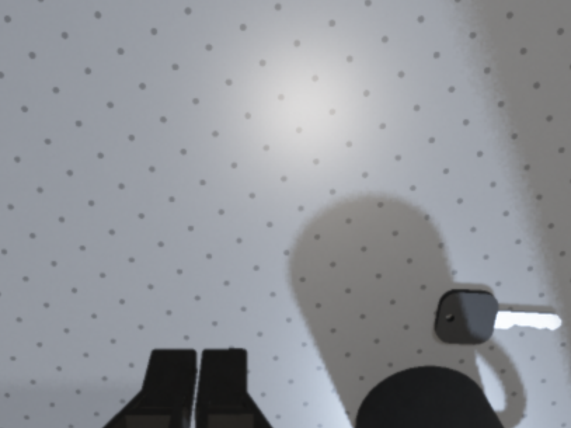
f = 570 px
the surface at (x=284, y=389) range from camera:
27.8 cm
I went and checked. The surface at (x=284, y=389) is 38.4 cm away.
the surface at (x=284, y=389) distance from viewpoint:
38.4 cm
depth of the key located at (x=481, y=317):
36.5 cm
